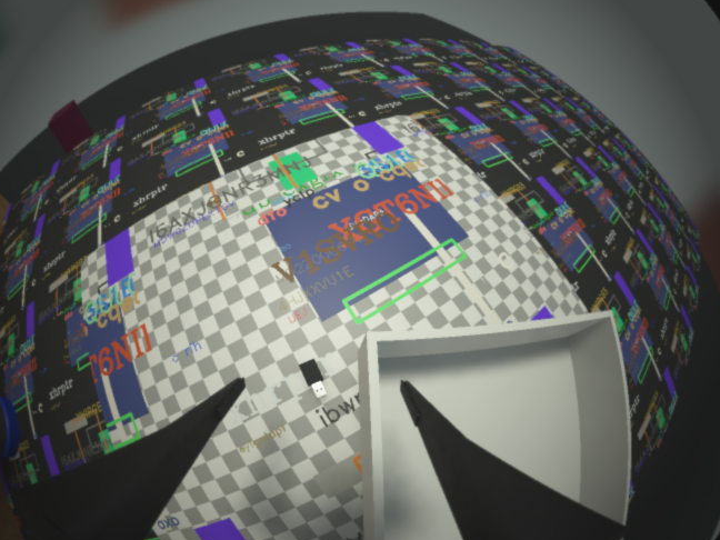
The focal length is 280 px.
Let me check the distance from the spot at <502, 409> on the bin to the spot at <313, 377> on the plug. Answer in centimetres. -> Roughly 17.4 centimetres.
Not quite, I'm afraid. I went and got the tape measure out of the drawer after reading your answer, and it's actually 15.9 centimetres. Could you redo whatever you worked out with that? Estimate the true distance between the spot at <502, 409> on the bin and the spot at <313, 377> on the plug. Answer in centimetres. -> 15.9 centimetres.
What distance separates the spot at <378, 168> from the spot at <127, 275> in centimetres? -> Roughly 30.1 centimetres.
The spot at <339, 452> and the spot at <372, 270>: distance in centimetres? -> Roughly 15.3 centimetres.
